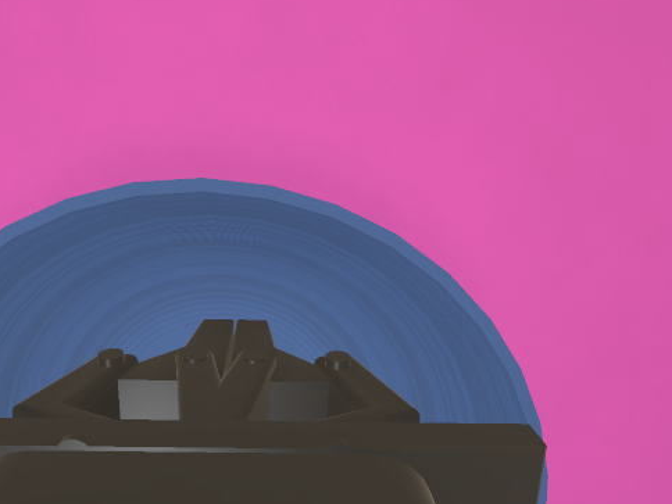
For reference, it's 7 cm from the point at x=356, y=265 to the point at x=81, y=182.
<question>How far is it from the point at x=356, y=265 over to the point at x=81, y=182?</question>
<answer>7 cm.</answer>
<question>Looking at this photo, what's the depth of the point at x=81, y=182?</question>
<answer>12.3 cm.</answer>
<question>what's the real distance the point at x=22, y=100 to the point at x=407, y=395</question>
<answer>11.6 cm.</answer>
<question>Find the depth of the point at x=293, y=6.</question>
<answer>12.1 cm.</answer>
